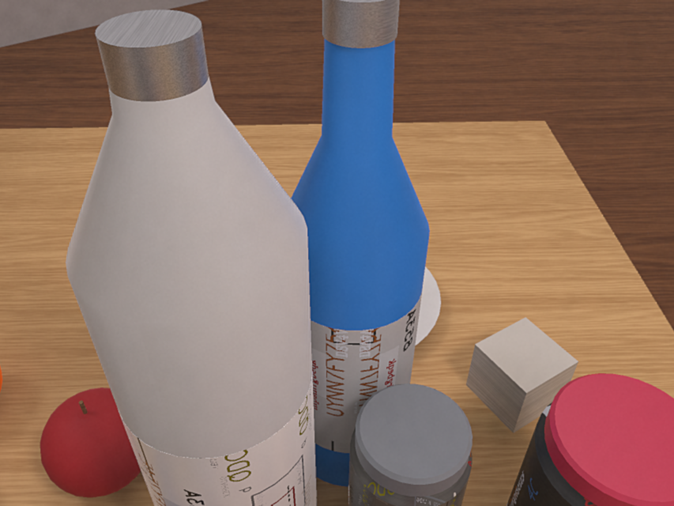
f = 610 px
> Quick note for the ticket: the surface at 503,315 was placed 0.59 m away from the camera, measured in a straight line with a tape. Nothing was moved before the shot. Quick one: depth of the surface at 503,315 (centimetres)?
59 centimeters
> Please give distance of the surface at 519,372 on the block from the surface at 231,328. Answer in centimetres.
30.9 centimeters
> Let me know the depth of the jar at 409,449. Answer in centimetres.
33.4 centimeters
